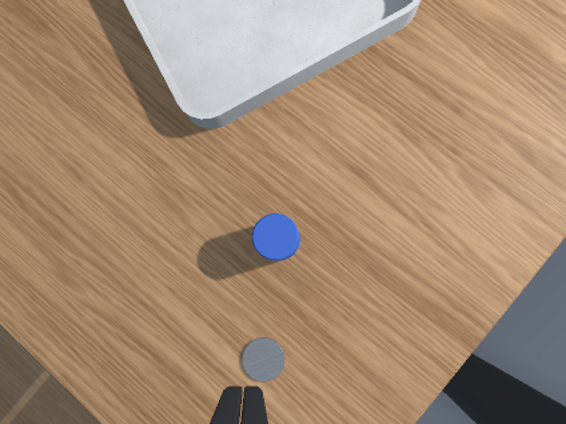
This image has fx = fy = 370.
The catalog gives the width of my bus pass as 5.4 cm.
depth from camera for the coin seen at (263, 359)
Around 21.9 cm.
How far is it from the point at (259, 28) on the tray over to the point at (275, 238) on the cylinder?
~14.3 cm
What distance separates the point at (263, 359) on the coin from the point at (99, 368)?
My estimate is 10.5 cm.
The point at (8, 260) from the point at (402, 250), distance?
Around 25.5 cm, point to point.
